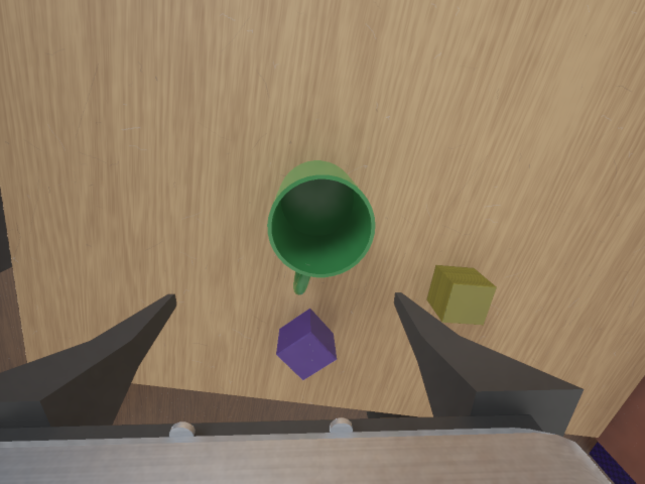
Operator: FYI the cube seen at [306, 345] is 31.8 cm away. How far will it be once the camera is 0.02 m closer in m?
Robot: 0.298 m
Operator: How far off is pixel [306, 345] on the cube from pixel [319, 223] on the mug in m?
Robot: approx. 0.128 m
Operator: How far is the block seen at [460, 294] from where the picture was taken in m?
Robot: approx. 0.306 m
